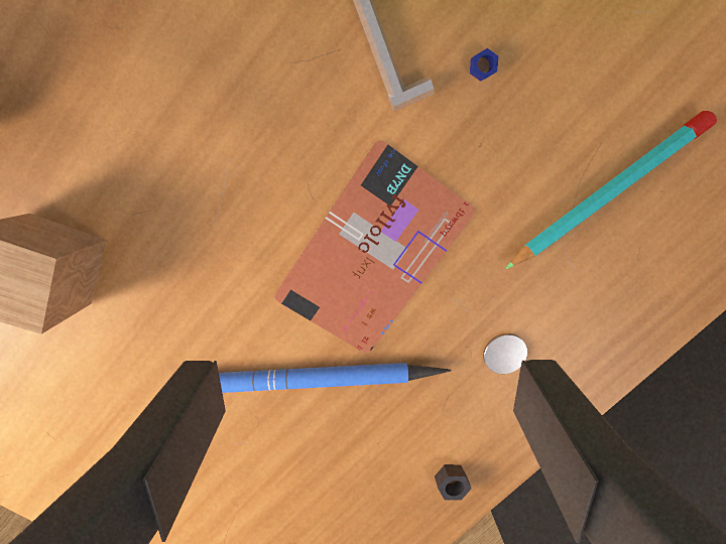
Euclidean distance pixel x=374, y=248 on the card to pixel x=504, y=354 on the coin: 8.5 cm.
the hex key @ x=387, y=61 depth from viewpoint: 15.3 cm.
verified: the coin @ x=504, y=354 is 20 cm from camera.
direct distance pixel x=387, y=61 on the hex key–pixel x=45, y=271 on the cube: 15.1 cm.
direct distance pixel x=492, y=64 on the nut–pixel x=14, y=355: 25.2 cm.
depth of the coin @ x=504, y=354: 20 cm.
